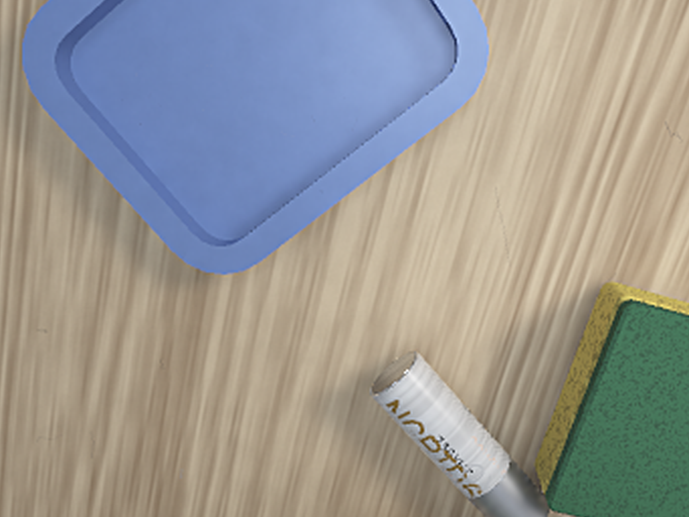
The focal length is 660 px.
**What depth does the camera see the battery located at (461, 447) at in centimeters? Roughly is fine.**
18 centimetres or so.

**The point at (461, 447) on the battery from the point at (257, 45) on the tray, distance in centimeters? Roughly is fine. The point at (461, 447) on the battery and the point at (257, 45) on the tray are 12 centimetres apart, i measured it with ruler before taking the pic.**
It's 12 centimetres.

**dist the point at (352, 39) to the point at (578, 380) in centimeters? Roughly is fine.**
Straight line: 11 centimetres.

